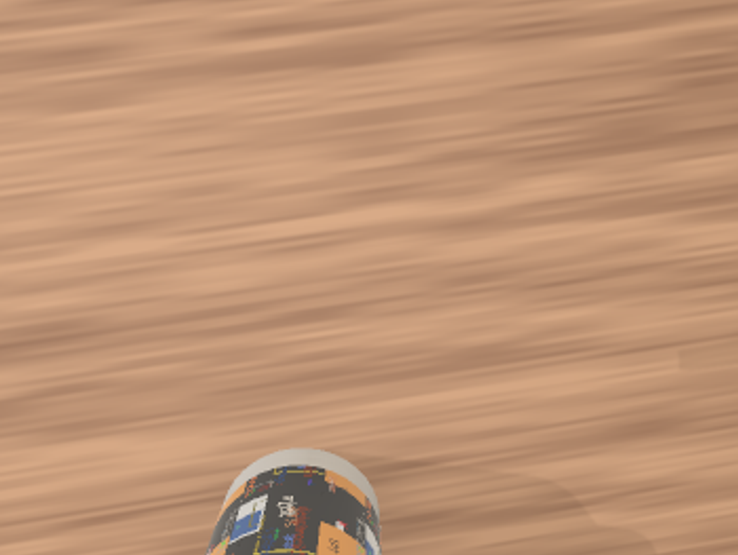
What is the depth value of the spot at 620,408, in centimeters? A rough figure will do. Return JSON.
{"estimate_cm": 31}
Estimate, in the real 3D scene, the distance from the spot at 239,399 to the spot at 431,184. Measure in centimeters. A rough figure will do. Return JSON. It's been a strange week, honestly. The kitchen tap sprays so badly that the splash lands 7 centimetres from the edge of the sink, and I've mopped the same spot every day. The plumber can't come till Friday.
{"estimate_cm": 11}
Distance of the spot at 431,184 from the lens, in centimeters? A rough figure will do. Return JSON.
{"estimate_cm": 29}
